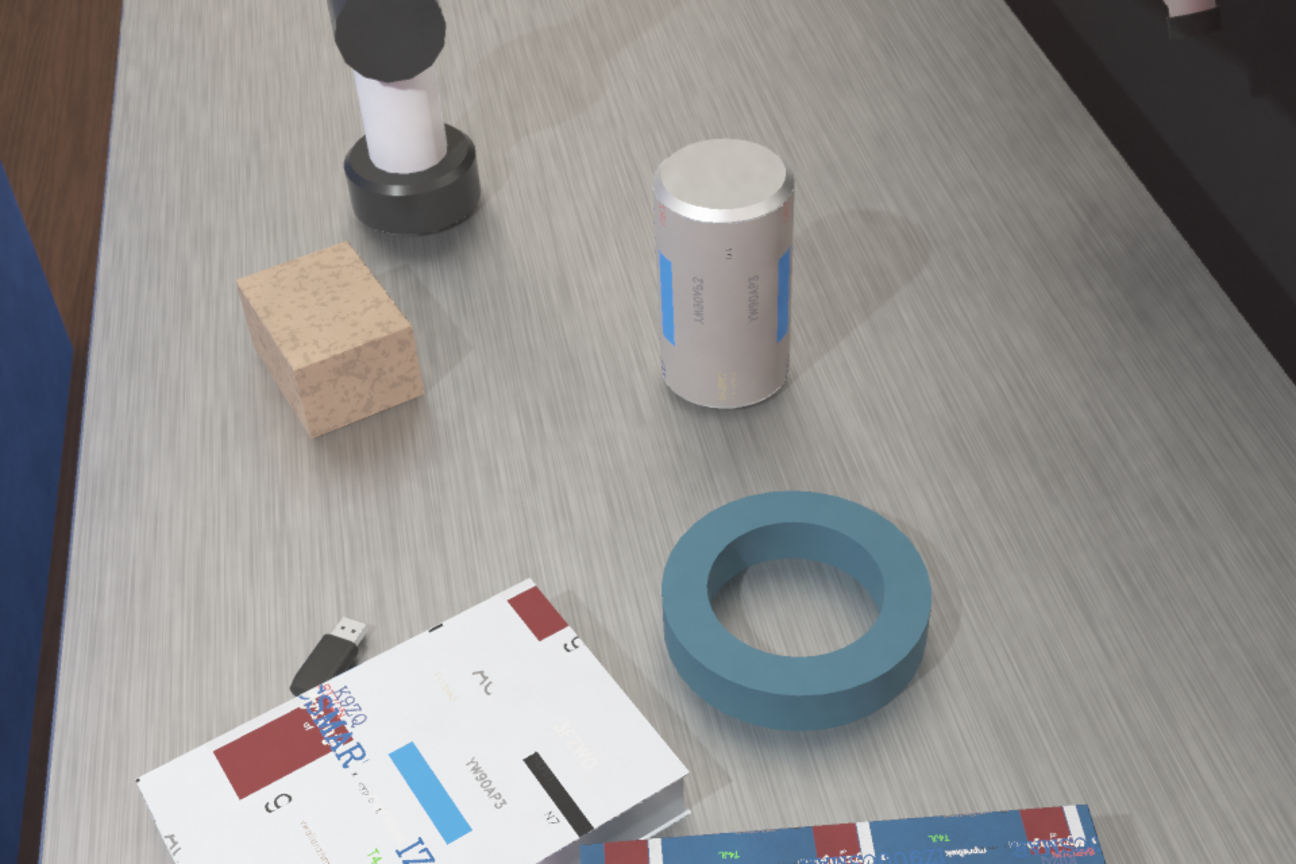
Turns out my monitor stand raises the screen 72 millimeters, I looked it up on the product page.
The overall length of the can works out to 132 millimeters.
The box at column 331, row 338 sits 771 millimeters from the camera.
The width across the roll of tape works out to 112 millimeters.
